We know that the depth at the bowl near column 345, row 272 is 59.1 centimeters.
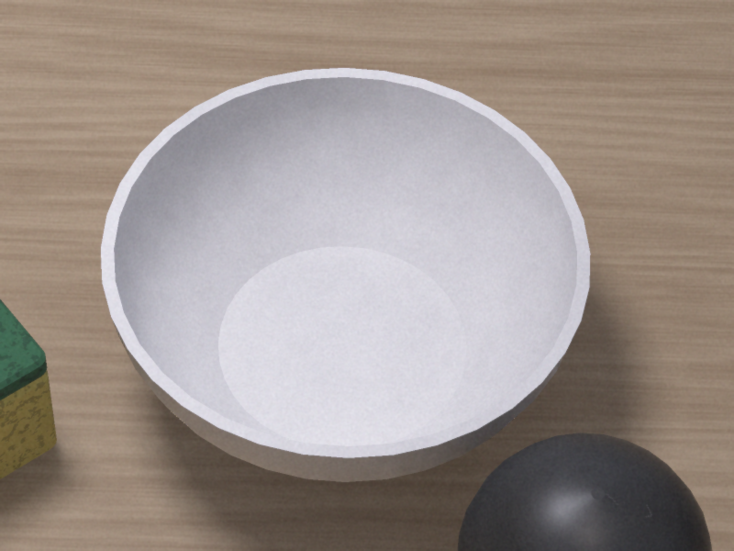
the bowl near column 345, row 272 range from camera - 59.1 centimeters
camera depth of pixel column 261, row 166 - 58.8 centimeters
